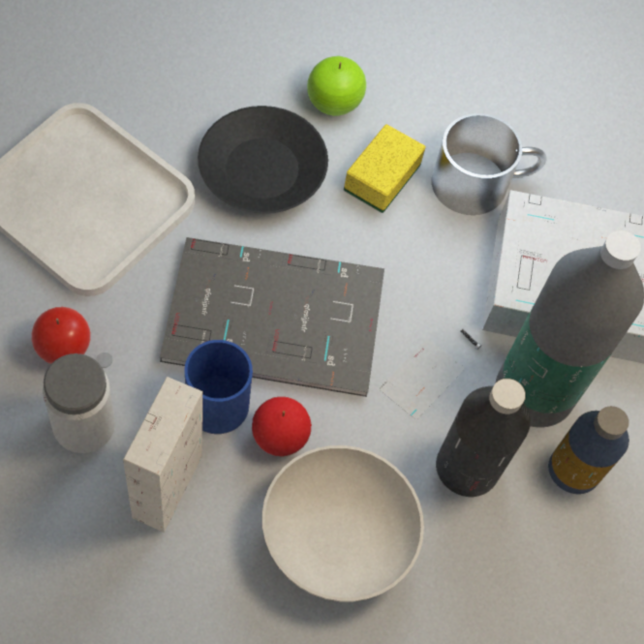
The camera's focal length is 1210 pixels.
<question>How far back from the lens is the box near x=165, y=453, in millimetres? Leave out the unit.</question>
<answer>1115</answer>
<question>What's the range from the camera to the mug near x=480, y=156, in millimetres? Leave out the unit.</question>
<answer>1470</answer>
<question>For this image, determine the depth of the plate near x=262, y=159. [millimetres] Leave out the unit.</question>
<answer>1470</answer>
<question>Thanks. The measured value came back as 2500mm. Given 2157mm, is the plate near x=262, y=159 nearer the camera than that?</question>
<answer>No</answer>
